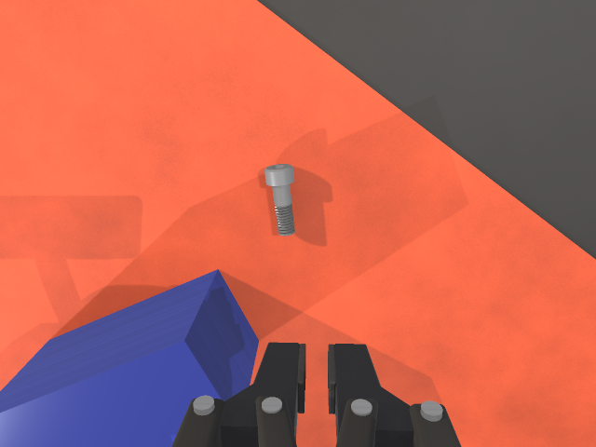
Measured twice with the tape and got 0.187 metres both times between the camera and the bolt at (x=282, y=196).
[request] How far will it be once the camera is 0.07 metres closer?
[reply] 0.117 metres
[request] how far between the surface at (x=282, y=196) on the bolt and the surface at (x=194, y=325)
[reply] 0.061 metres
